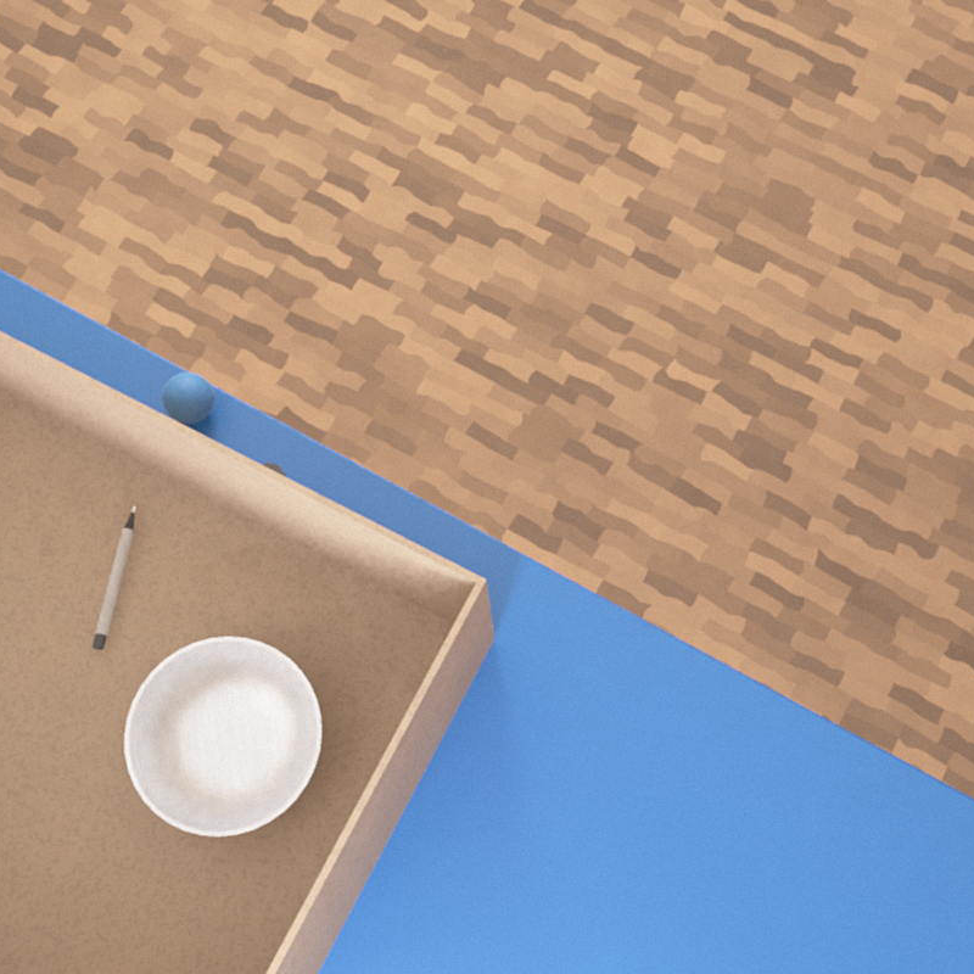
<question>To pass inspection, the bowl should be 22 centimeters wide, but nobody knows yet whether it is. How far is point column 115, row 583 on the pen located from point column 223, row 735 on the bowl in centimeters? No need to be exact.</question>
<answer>~14 centimeters.</answer>
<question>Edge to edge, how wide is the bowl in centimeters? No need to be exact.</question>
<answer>~14 centimeters.</answer>
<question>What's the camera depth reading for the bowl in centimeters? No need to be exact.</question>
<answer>~99 centimeters.</answer>
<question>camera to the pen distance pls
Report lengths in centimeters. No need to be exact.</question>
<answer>~102 centimeters.</answer>
